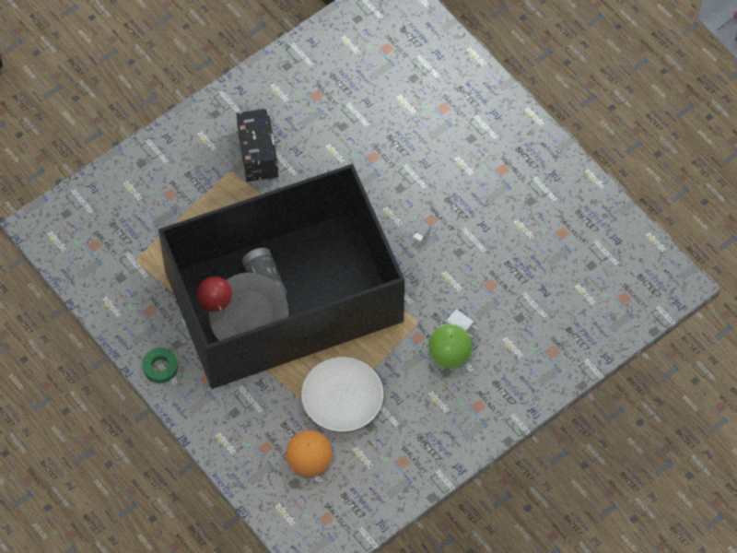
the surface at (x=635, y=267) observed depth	4.51 meters
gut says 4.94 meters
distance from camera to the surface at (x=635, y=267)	4.51 meters
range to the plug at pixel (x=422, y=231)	4.53 meters
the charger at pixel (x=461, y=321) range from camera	4.43 meters
